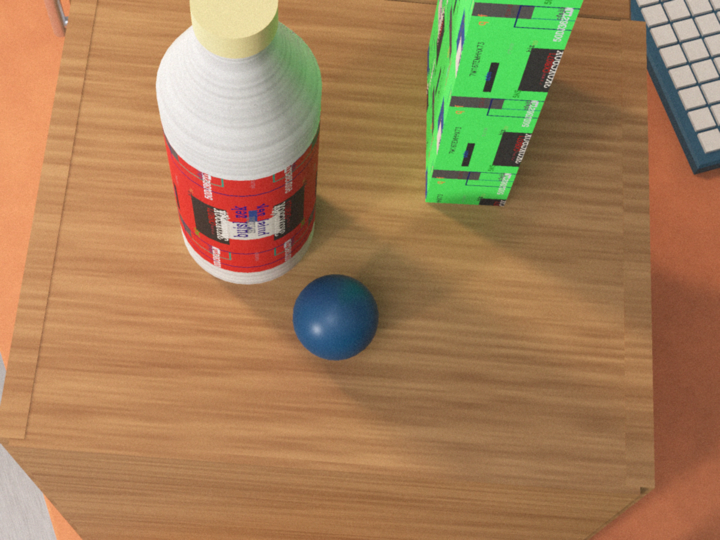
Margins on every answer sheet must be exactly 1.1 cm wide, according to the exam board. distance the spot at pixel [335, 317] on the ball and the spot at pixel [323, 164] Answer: 10 cm
